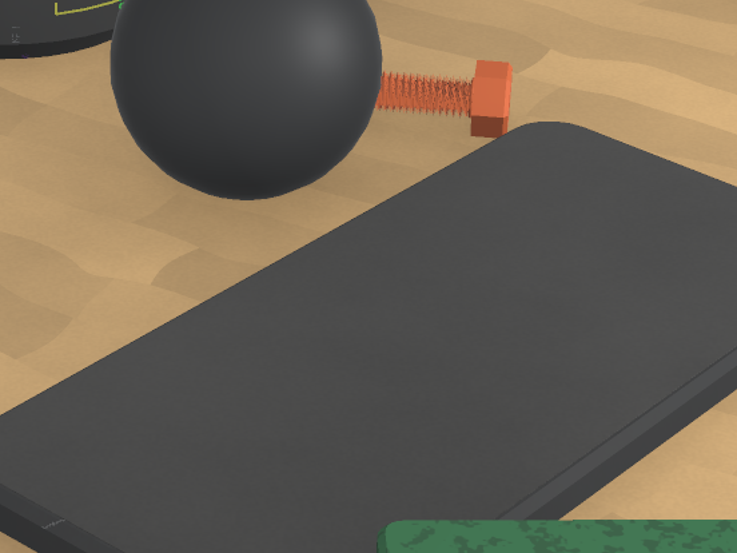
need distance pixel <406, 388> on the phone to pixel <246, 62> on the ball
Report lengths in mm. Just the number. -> 70
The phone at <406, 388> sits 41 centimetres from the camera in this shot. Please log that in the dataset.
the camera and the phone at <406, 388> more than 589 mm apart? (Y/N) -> N
